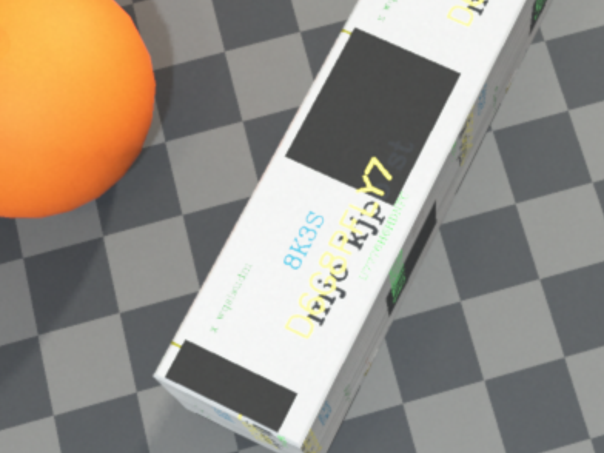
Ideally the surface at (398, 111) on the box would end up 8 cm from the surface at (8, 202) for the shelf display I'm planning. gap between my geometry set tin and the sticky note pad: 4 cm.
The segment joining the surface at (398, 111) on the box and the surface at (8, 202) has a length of 10 cm.
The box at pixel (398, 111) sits 34 cm from the camera.
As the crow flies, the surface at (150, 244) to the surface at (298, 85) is 6 cm.
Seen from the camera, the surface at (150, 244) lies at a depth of 39 cm.
